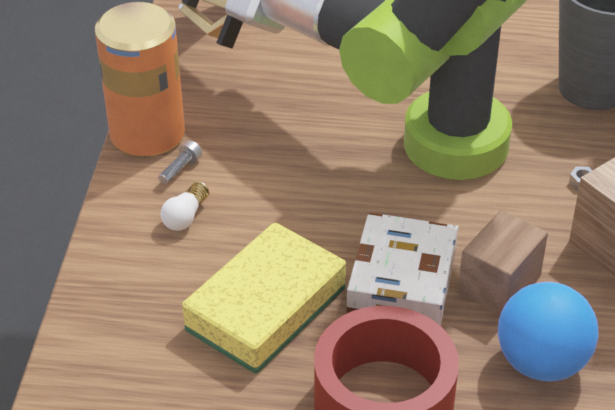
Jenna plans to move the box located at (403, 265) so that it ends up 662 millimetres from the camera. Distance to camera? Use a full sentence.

The camera is separated from the box located at (403, 265) by 1022 millimetres.

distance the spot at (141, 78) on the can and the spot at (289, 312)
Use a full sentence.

The spot at (141, 78) on the can and the spot at (289, 312) are 247 millimetres apart.

